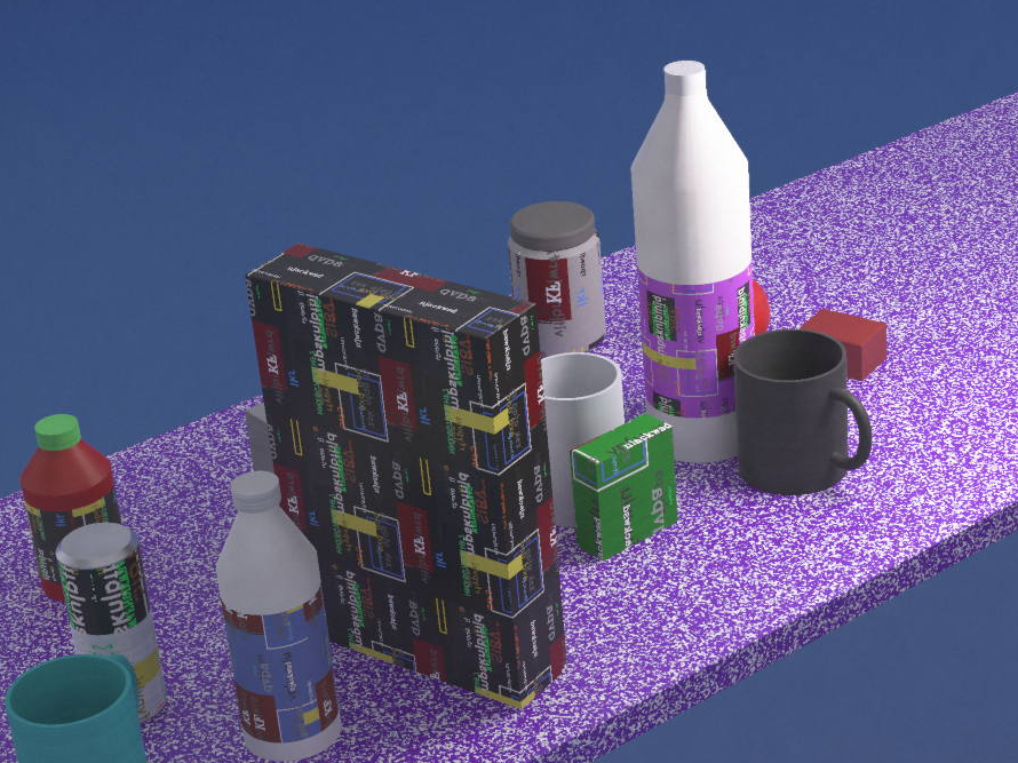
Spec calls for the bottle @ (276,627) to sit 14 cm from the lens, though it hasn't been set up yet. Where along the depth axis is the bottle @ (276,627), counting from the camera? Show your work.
Real size: about 6.3 cm
Opposite edges: (224, 623), (323, 608)
Size in pixels = sqrt((323 - 224)^2 + (623 - 608)^2) = 100 px
Focal length: about 2460 px
Distance = focal length * real size / size in pixels = 2460 * 6.3 / 100 = 155.0 cm
